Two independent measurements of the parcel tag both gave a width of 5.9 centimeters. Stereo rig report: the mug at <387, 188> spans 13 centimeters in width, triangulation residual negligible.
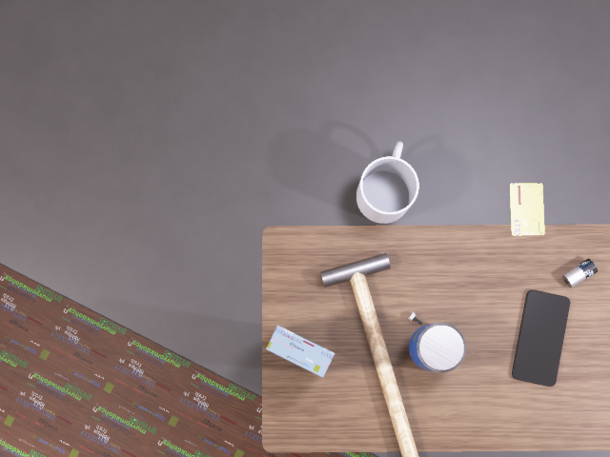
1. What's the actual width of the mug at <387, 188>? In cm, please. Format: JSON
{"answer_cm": 13}
